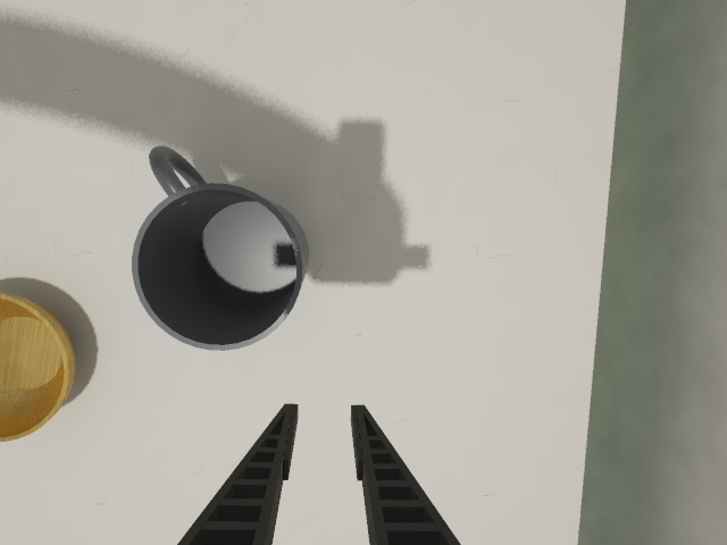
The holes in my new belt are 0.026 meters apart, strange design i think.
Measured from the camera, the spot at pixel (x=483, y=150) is 0.305 meters away.
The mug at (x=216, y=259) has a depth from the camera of 0.289 meters.
